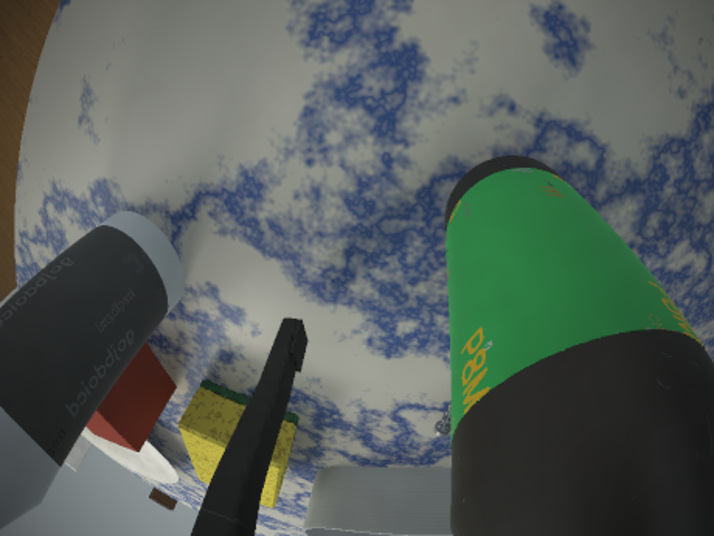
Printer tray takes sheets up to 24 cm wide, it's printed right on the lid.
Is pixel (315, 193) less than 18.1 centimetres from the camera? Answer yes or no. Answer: yes
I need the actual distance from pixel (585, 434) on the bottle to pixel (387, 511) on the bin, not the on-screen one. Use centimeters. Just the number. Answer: 21.8
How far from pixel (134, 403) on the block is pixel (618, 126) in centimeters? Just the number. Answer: 27.1
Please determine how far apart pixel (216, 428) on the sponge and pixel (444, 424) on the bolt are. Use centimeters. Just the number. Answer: 12.8
